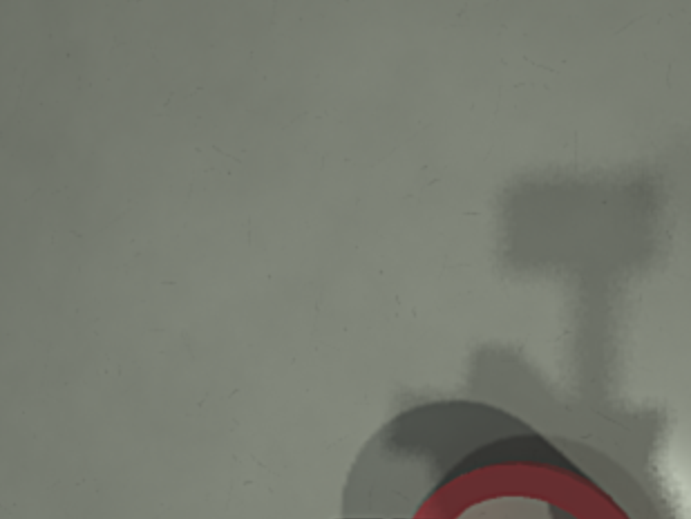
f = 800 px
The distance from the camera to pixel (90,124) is 43 centimetres.
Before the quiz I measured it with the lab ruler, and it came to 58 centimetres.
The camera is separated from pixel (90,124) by 58 centimetres.
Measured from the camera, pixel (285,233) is 52 centimetres away.
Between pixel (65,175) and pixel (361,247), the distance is 23 centimetres.
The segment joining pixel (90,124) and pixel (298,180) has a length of 17 centimetres.
